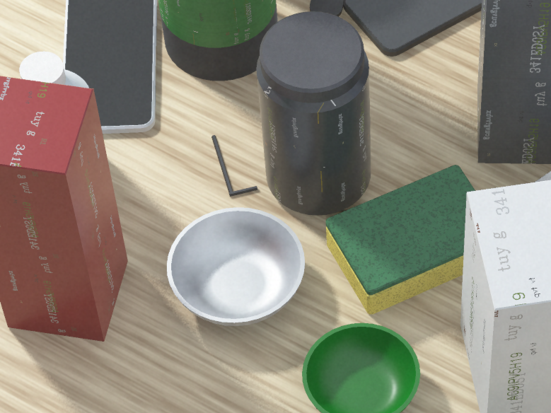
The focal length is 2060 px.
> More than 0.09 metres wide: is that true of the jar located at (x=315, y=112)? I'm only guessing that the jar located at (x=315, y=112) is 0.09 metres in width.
nope
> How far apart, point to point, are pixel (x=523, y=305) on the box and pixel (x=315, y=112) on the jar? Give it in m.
0.22
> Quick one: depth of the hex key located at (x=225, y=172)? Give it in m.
1.52
